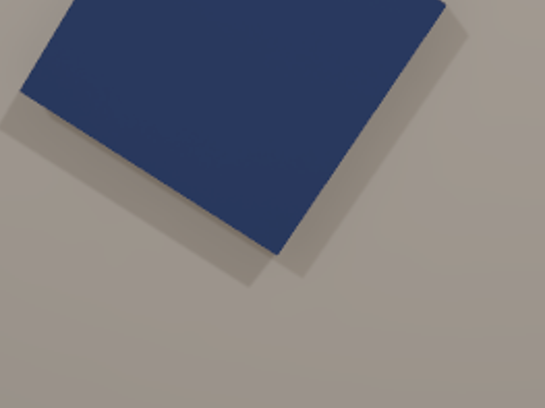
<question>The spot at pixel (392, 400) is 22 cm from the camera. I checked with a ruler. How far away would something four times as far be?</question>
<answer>88 cm</answer>
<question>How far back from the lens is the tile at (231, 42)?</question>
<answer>19.9 cm</answer>
